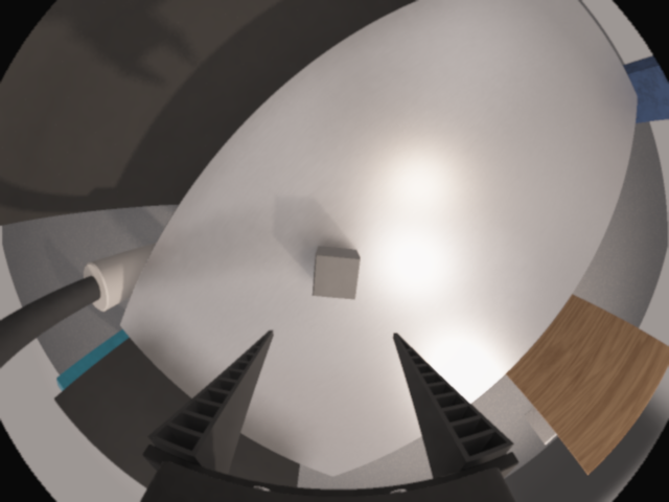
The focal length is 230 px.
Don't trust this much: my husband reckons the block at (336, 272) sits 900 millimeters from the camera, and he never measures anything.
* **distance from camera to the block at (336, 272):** 214 millimeters.
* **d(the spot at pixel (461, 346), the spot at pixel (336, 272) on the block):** 225 millimeters.
